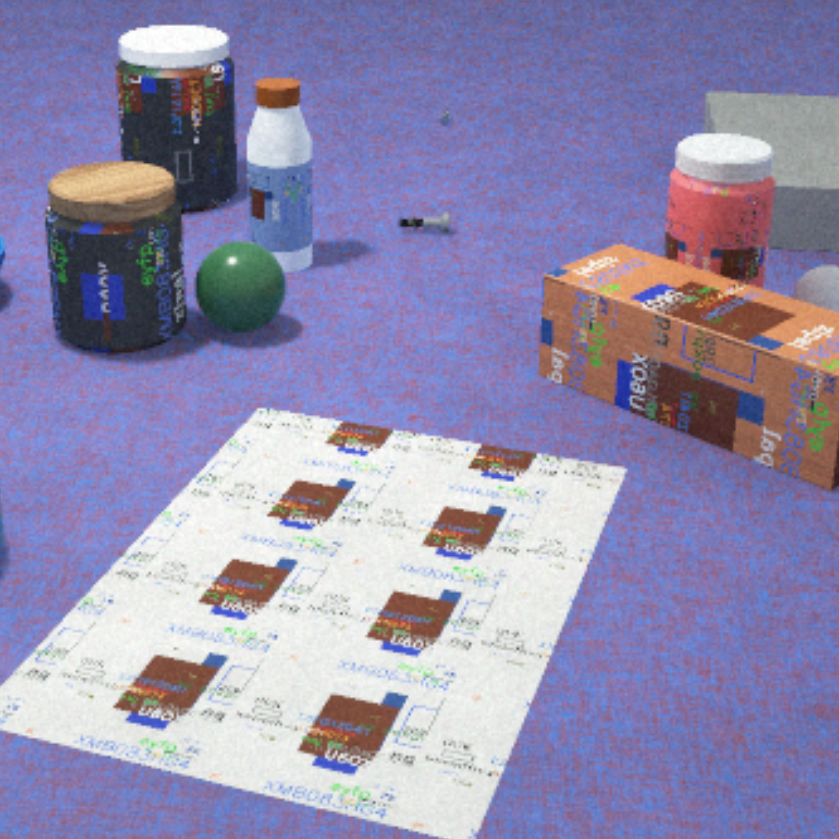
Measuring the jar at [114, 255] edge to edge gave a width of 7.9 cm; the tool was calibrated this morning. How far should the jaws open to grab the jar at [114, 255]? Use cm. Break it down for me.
Real size: about 7.9 cm (from the question)
There's nothing to calculate: the width is 7.9 cm.
